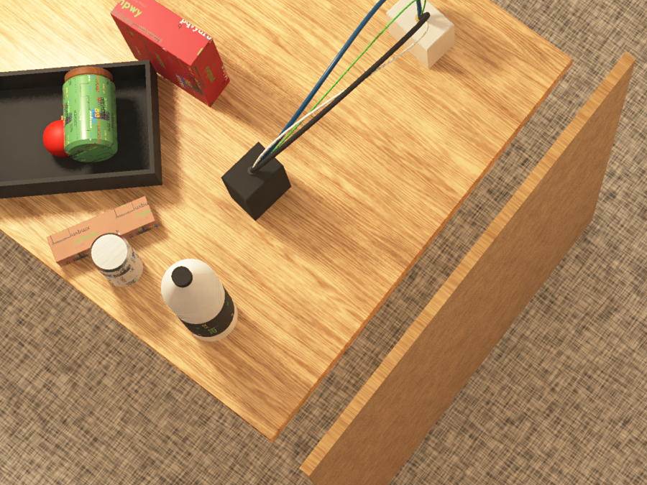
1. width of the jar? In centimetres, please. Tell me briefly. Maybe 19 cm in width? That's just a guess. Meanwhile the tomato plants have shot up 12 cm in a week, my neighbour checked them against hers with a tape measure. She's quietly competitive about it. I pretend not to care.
8 centimetres wide.
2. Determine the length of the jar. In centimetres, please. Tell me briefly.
Roughly 16 centimetres at its longest.
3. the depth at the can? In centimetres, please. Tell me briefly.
282 centimetres.
